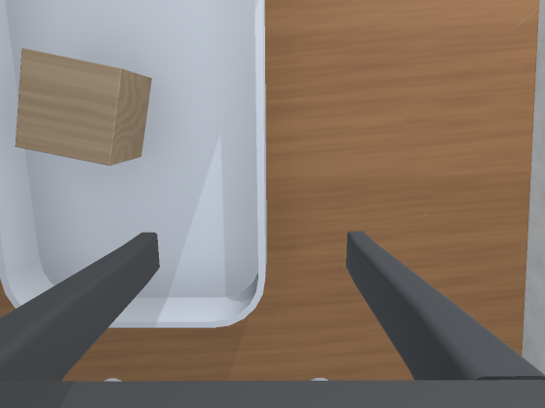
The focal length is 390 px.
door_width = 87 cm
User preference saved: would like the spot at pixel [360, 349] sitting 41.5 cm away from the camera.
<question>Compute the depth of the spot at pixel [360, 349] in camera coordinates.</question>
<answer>around 31.3 cm</answer>
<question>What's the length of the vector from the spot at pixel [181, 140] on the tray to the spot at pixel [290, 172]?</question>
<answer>around 8 cm</answer>
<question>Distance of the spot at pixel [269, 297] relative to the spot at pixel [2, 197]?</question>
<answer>around 19.5 cm</answer>
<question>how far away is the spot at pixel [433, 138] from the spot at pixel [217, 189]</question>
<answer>around 15.7 cm</answer>
